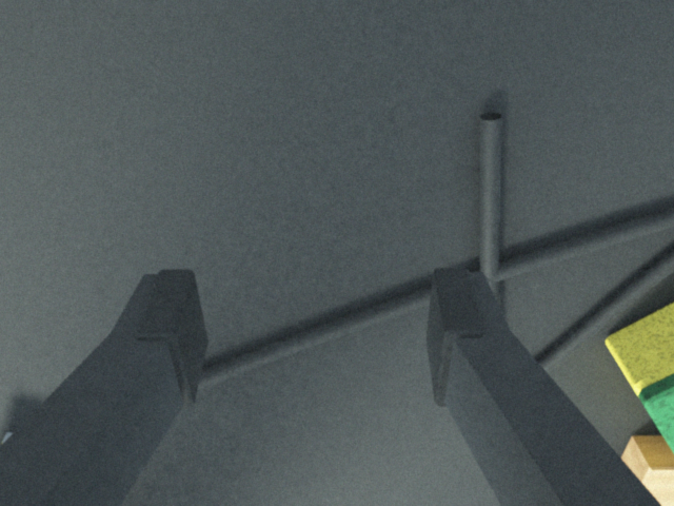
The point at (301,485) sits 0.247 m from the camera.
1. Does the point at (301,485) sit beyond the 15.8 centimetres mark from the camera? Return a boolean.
true
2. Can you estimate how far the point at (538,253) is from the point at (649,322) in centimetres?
5.1
